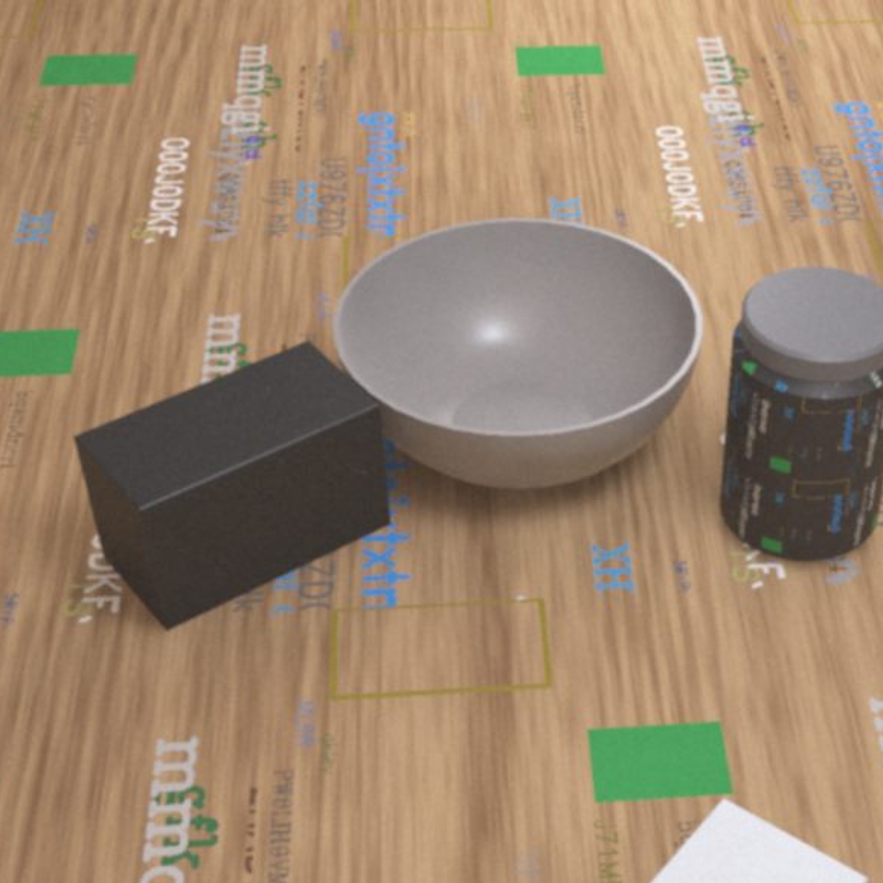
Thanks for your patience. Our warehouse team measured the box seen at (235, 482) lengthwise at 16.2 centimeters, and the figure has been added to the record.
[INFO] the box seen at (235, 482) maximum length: 16.2 centimeters.
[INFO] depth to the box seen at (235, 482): 91.4 centimeters.
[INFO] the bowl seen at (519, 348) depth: 111.2 centimeters.
